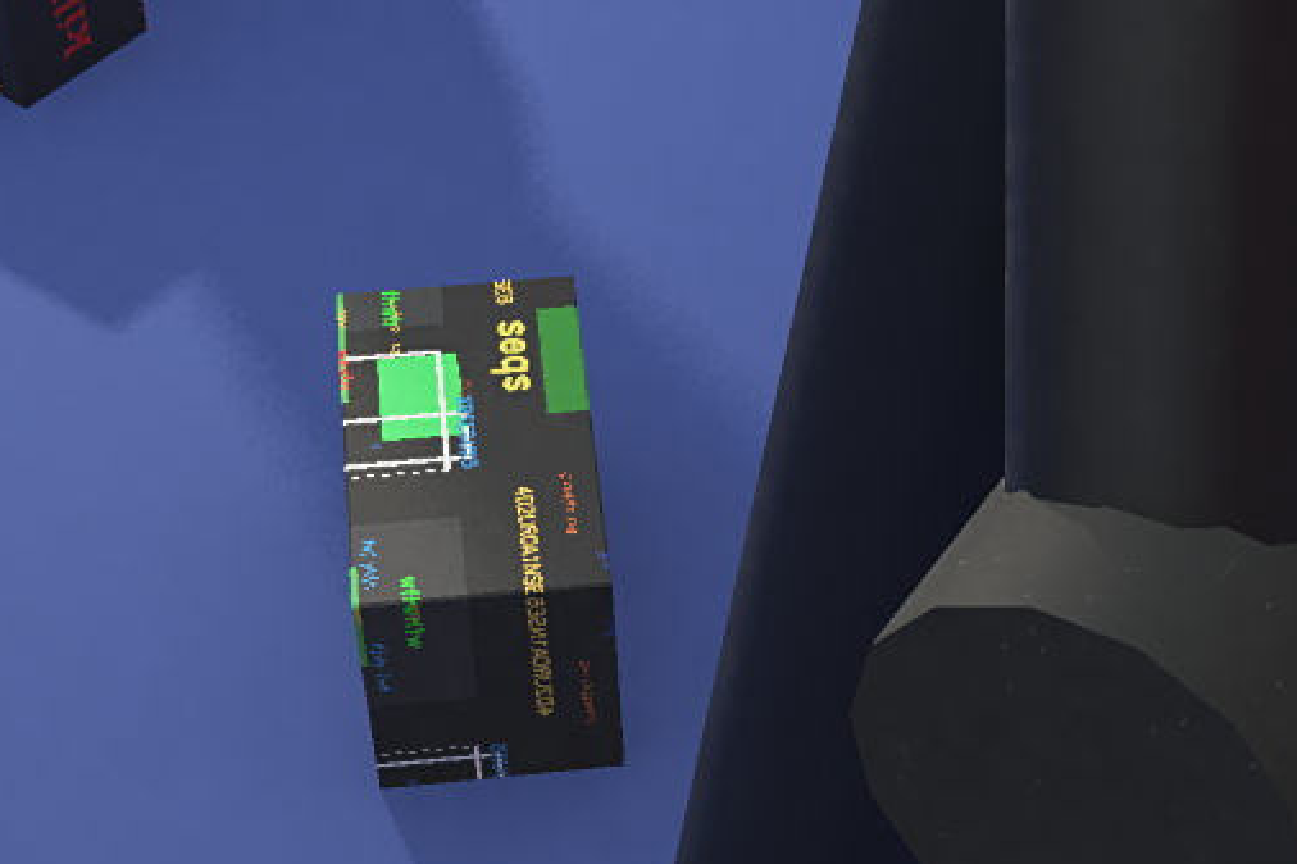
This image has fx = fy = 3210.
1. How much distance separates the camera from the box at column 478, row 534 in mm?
886 mm
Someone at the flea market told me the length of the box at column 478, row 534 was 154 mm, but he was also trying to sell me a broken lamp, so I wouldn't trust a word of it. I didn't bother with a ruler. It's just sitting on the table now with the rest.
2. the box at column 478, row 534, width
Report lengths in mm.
70 mm
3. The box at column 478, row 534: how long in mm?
150 mm
